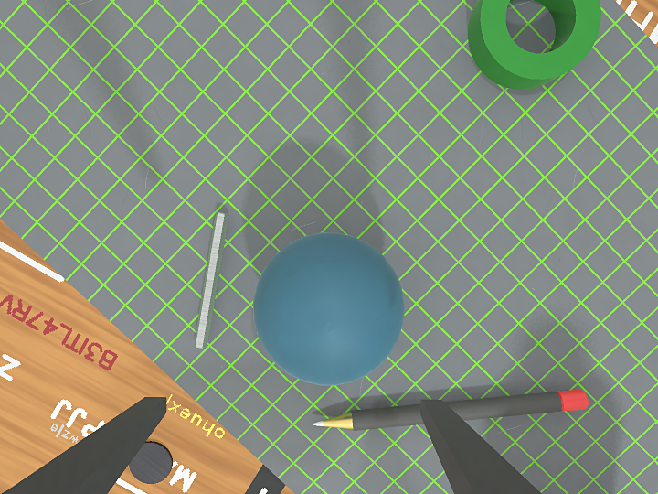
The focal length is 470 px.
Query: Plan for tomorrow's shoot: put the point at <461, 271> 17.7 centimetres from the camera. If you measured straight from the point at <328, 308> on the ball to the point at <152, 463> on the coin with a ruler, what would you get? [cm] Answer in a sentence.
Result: The segment joining the point at <328, 308> on the ball and the point at <152, 463> on the coin has a length of 15.2 centimeters.
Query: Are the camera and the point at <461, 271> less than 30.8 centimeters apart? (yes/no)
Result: yes
